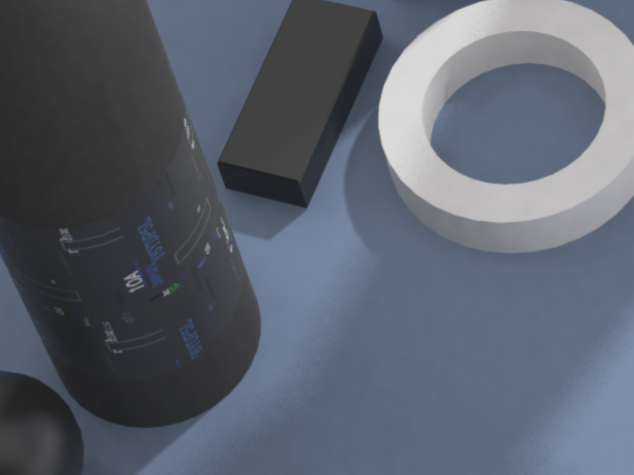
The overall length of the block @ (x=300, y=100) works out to 0.09 m.
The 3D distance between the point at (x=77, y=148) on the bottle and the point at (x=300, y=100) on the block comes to 0.23 m.
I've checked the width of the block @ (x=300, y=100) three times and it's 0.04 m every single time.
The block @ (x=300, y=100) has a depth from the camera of 1.38 m.
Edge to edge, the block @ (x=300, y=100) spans 0.04 m.
